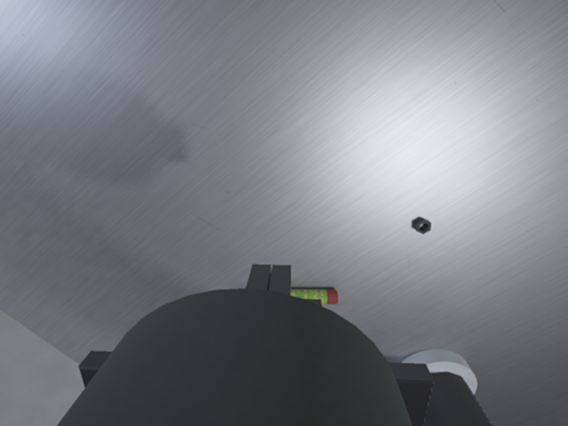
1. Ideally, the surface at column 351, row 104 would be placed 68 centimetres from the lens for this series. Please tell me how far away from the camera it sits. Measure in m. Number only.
0.24
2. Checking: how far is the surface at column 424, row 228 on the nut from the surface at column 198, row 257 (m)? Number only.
0.218
